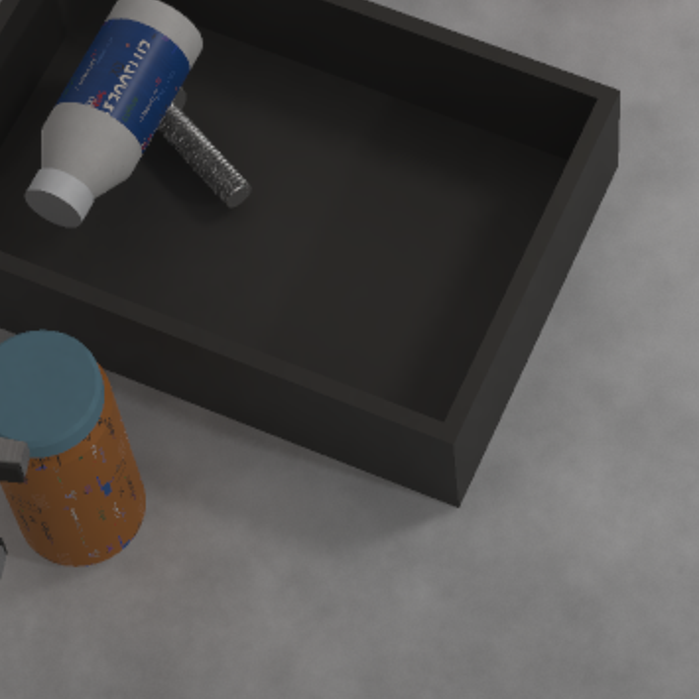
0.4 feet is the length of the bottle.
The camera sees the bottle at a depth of 4.6 feet.
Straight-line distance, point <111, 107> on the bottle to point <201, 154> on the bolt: 0.2 feet.
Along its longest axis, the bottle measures 0.4 feet.
